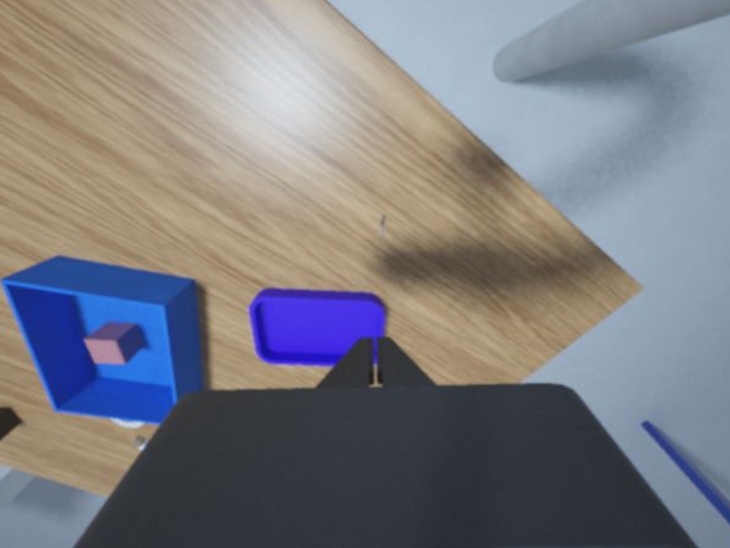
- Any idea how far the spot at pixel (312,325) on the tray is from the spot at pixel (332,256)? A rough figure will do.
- About 10 cm.
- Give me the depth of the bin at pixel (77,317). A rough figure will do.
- About 39 cm.
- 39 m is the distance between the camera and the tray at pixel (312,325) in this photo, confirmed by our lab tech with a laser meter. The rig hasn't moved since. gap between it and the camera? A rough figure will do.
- It looks closer to 39 cm, so I'd double-check that 39 m.
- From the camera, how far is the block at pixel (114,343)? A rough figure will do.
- About 36 cm.
